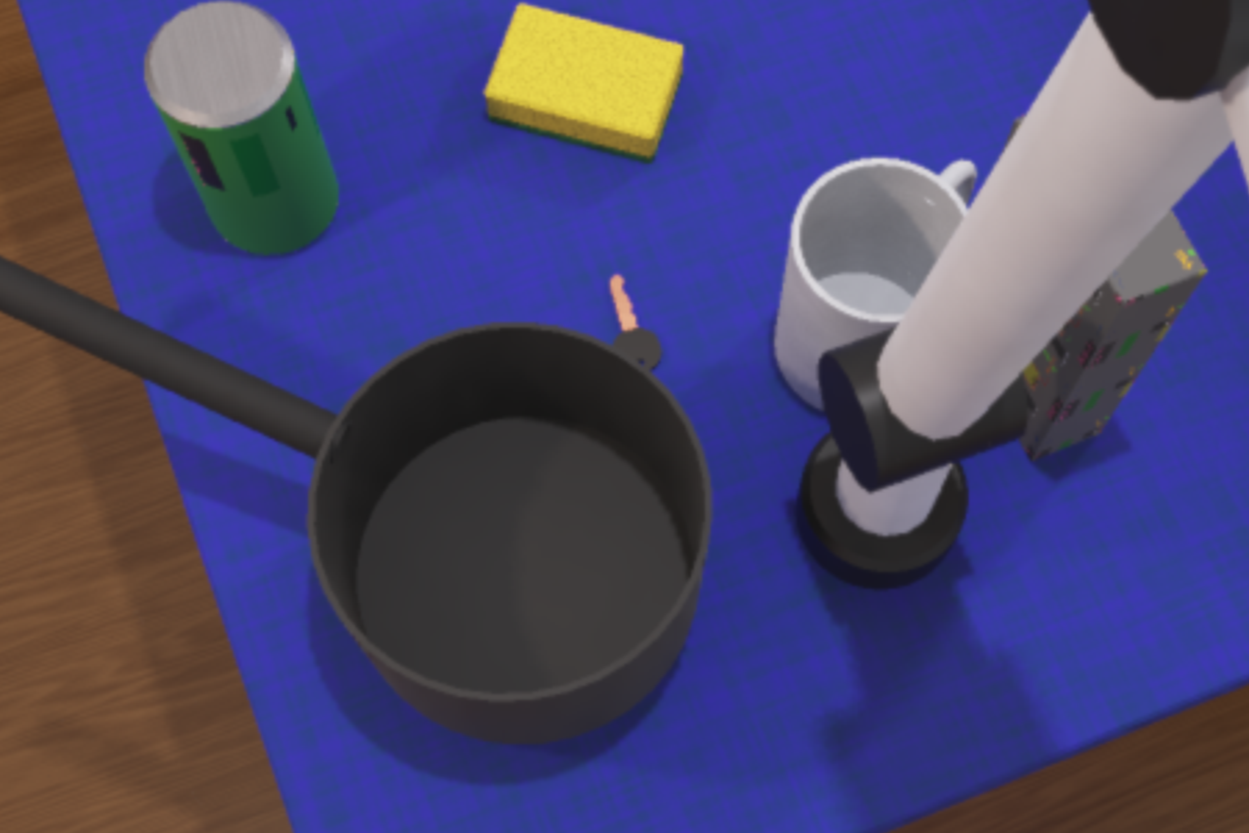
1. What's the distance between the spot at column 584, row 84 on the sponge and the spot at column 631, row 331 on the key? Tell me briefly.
131 mm or so.
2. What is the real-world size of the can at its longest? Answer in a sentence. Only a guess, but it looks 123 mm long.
That's around 127 mm.
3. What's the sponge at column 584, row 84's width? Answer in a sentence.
My estimate is 63 mm.
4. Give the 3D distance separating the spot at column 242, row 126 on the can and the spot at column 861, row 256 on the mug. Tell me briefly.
Looks like 299 mm.
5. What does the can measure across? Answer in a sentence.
It's about 63 mm across.
